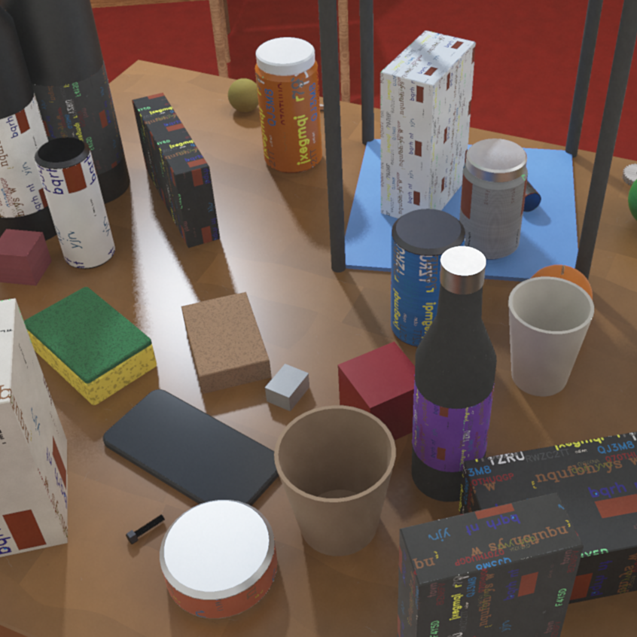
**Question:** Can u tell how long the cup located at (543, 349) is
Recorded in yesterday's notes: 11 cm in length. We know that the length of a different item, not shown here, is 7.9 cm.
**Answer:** 11 cm

